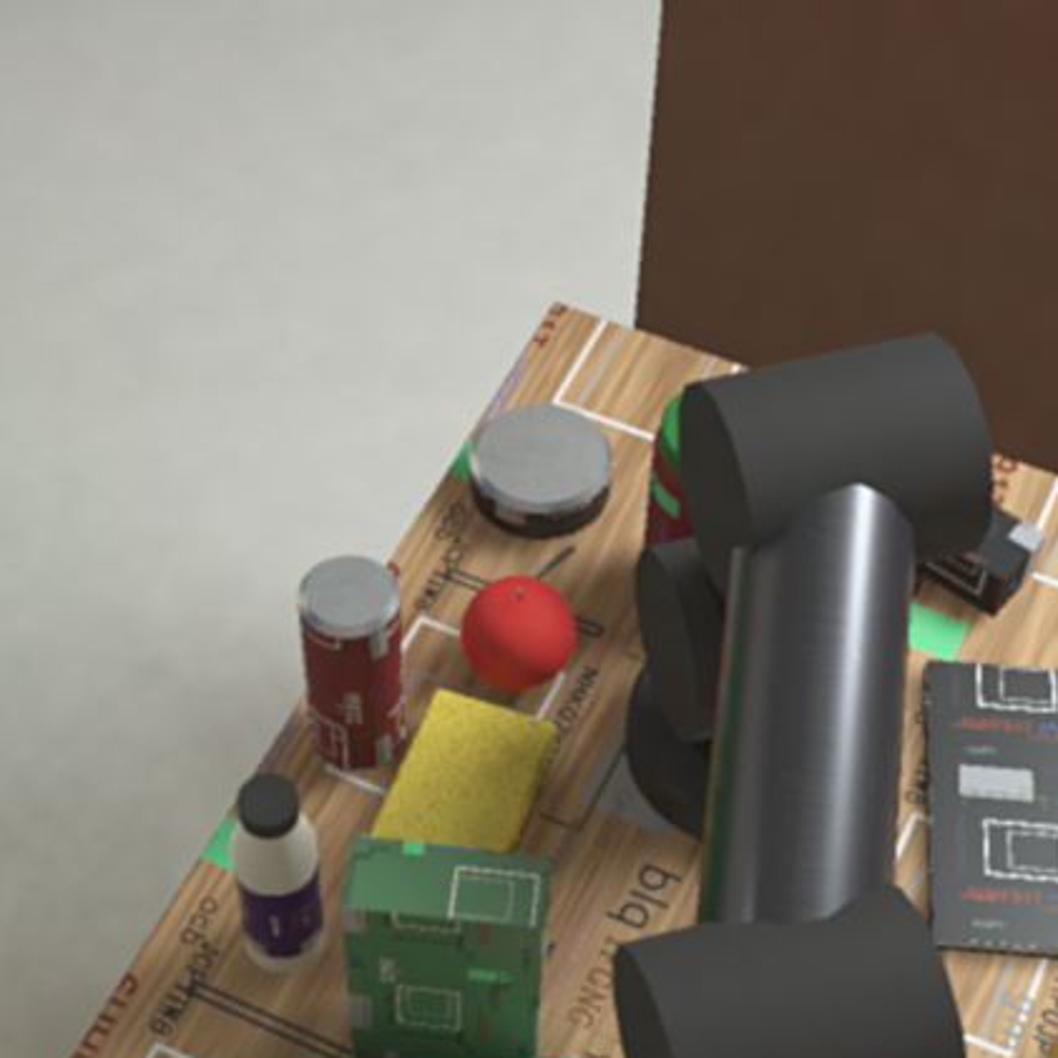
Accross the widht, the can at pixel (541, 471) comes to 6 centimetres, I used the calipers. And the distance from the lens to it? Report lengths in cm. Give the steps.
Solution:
True size ≈ 6.0 cm (given)
Opposite edges: (471, 471), (611, 471)
Apparent size = 611 − 471 = 140 px
Focal length ≈ 2330 px
Distance from the camera = focal length × true size / apparent size = 2330 × 6.0 / 140 = 99.9 cm
